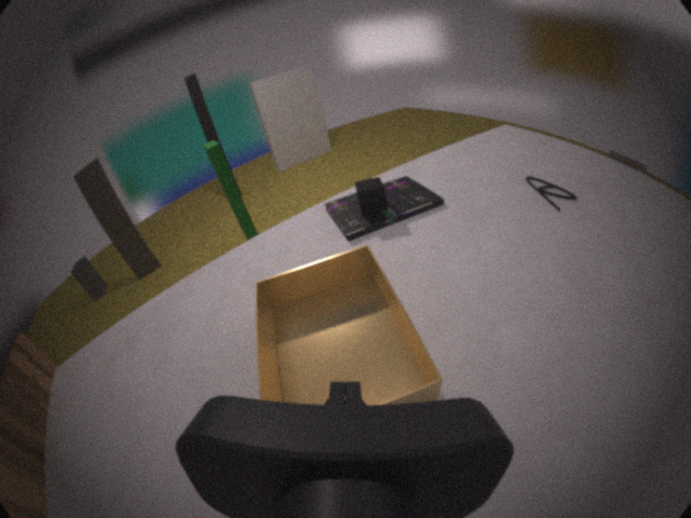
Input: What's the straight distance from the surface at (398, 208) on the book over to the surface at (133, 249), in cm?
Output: About 254.6 cm.
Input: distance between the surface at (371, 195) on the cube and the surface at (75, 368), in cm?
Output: I'd say 63 cm.
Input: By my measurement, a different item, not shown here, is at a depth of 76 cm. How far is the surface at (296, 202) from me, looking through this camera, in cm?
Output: Roughly 241.4 cm from the viewpoint.
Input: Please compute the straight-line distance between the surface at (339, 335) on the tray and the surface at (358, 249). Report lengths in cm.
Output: I'd say 9.3 cm.
